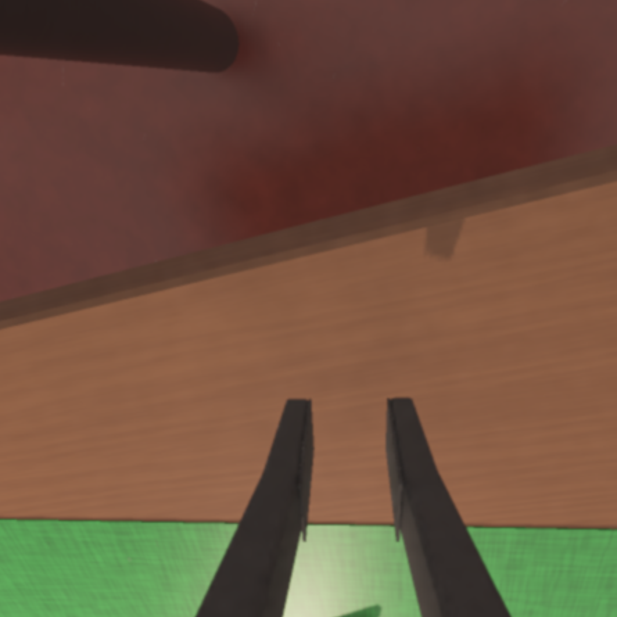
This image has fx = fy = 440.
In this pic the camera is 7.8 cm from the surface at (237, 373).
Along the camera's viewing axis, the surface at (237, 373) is 7.8 cm out.
